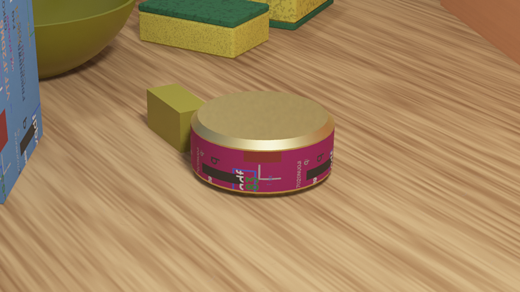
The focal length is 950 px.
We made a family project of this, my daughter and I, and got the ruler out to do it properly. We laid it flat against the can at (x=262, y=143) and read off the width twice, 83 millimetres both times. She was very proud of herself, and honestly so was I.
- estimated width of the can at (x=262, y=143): 83 millimetres
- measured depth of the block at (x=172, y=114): 593 millimetres
